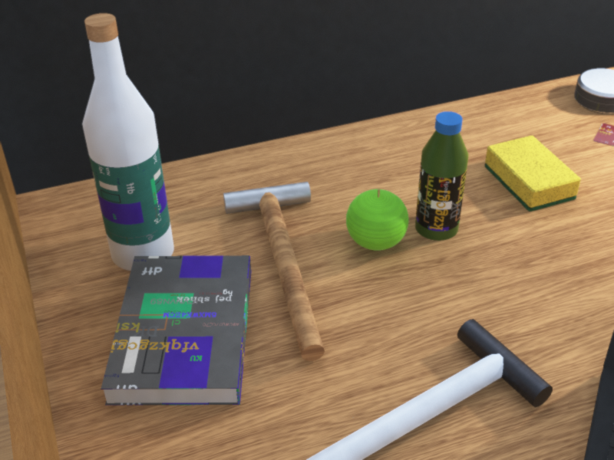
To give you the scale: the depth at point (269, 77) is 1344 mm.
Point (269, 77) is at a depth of 1344 mm.
